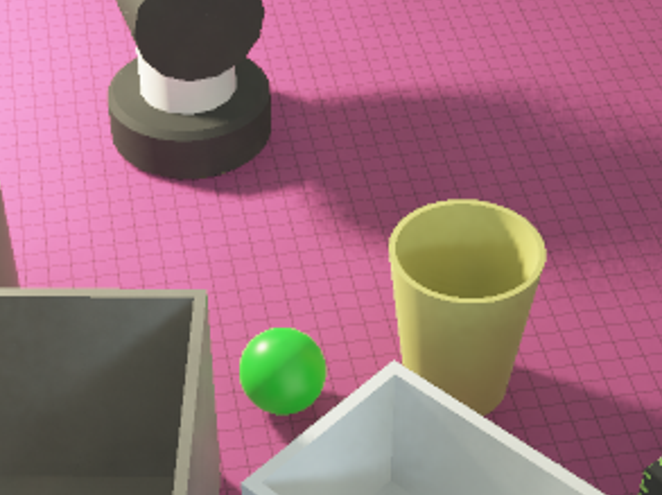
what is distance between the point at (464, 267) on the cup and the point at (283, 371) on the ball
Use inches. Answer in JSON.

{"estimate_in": 4.2}

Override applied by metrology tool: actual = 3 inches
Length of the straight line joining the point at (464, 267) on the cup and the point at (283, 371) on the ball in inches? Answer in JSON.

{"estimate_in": 3}

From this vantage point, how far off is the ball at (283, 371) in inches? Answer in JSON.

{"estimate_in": 20.5}

